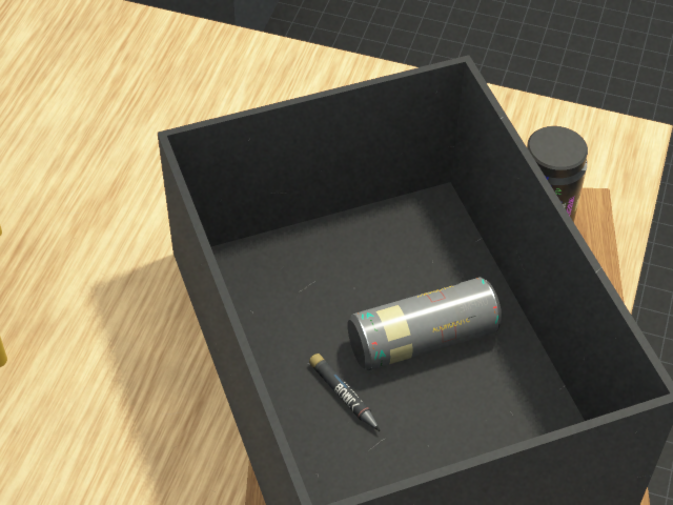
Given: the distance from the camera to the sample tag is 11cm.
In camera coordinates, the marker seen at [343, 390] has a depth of 117cm.
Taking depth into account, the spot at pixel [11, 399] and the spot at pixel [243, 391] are 25cm apart.
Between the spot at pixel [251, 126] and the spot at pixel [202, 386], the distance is 24cm.
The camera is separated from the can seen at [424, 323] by 117cm.
